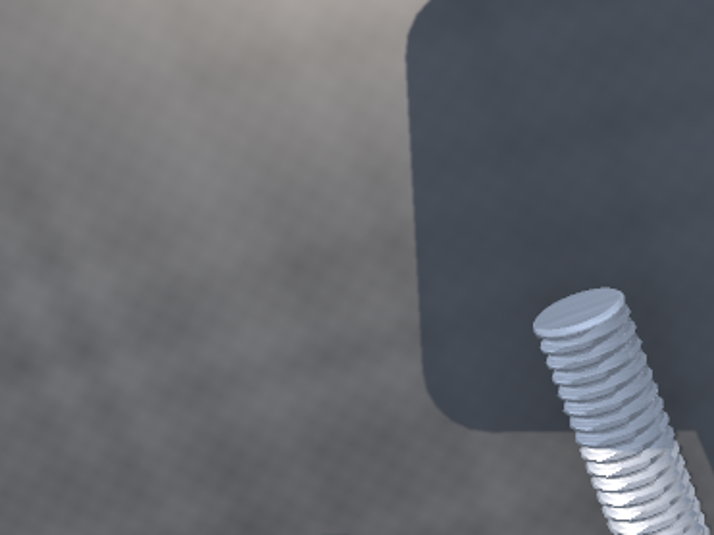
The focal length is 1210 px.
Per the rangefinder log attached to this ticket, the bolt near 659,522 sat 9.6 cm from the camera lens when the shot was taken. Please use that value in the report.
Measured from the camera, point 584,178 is 9.8 cm away.
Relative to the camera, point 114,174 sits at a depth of 10.2 cm.
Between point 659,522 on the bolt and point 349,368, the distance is 2.9 cm.
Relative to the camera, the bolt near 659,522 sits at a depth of 9.6 cm.
